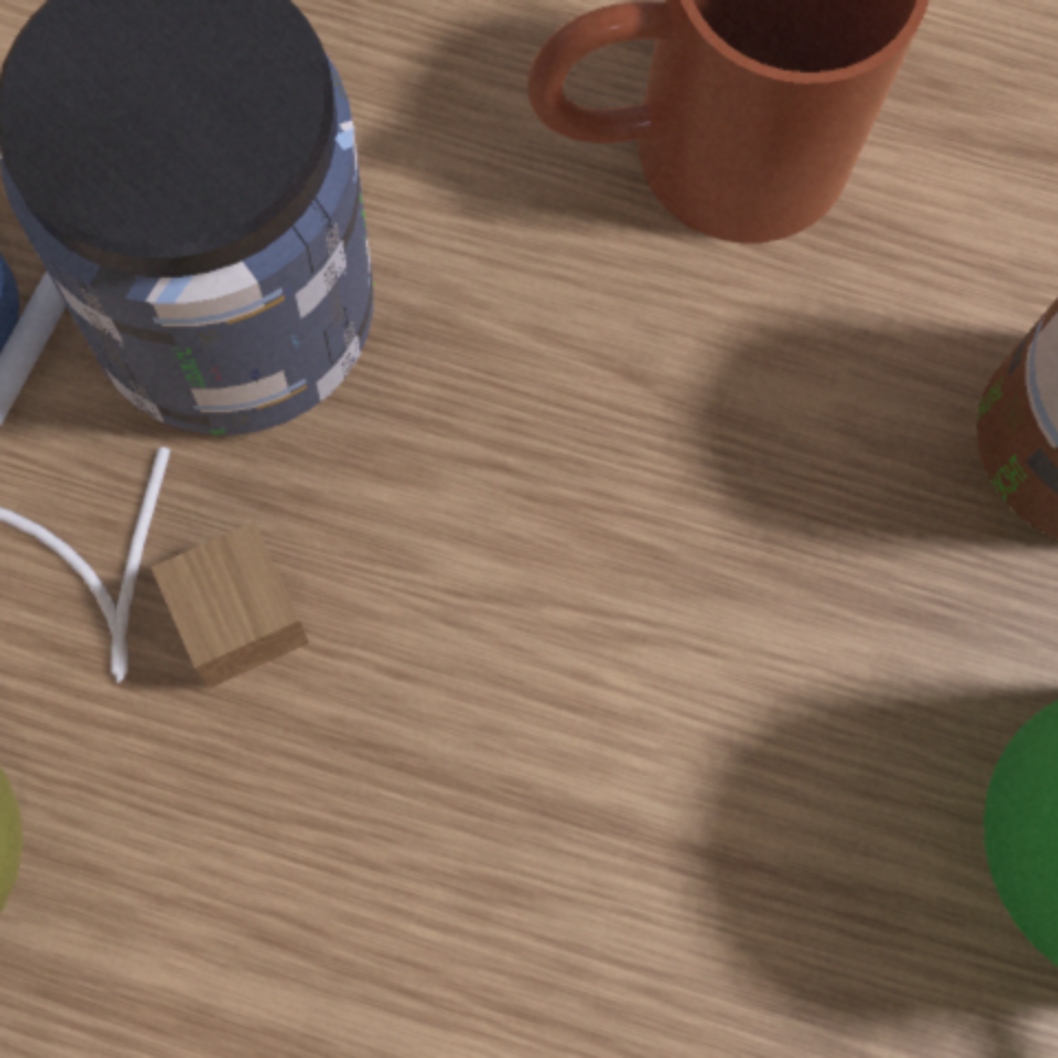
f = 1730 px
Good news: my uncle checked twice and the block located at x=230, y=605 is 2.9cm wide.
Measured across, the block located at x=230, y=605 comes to 2.9cm.
